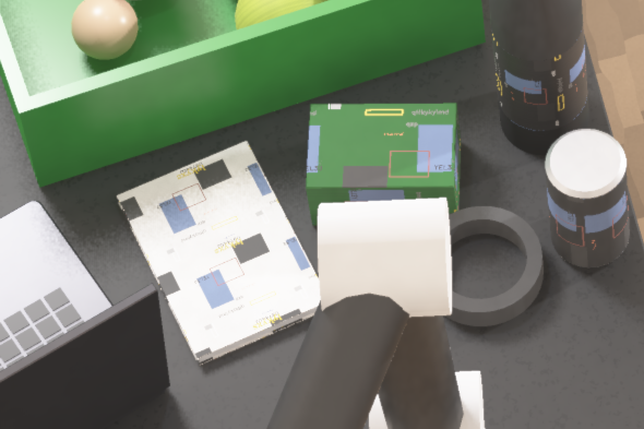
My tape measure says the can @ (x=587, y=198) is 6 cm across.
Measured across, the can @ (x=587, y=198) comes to 6 cm.
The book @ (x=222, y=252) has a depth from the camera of 340 cm.
